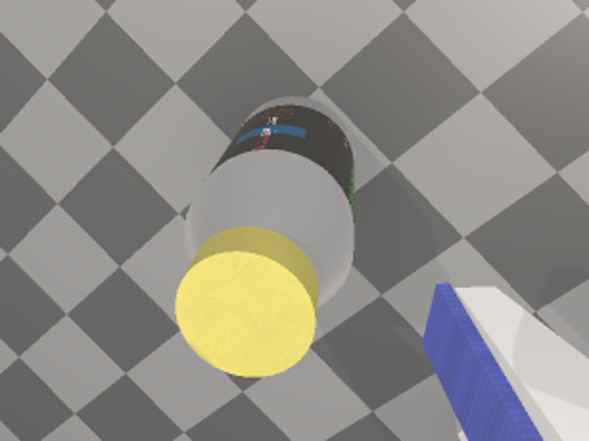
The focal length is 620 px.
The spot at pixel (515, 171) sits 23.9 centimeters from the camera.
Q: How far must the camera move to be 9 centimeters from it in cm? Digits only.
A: 14.9
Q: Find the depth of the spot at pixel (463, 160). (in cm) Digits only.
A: 23.9
